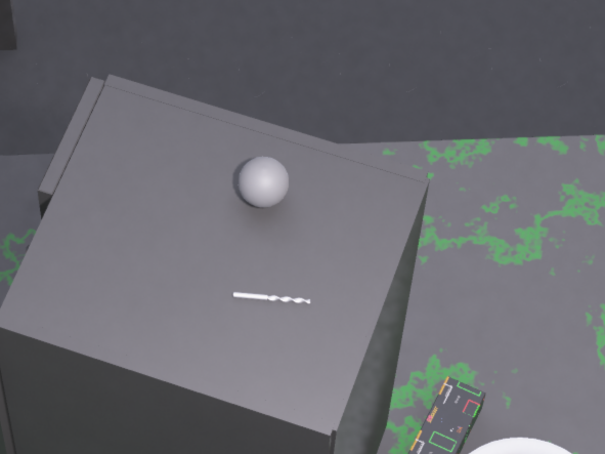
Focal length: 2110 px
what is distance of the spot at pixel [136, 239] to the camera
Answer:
Approximately 1.77 metres
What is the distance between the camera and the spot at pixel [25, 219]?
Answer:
Approximately 2.35 metres
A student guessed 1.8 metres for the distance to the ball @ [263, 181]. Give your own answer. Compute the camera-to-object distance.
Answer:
Approximately 1.76 metres
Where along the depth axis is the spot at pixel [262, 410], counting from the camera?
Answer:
Approximately 1.7 metres
